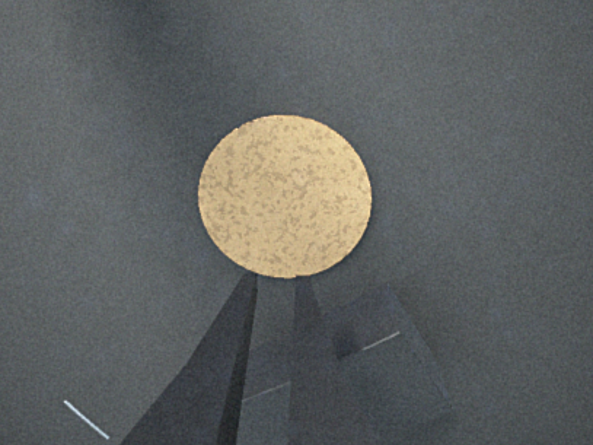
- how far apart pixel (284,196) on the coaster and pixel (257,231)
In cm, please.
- 2.5 cm
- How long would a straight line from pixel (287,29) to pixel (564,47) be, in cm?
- 14.5 cm
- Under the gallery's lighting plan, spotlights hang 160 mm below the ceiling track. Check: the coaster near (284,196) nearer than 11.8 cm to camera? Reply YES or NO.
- NO
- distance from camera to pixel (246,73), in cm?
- 17.9 cm
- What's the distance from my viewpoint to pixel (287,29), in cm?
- 17 cm
